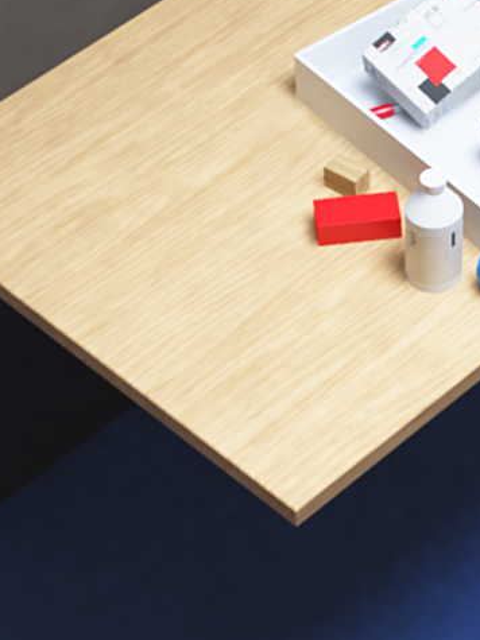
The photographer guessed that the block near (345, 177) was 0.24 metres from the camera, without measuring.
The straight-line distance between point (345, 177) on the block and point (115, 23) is 0.46 metres.
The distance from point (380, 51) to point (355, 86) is 0.1 metres.
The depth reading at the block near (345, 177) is 3.05 metres.
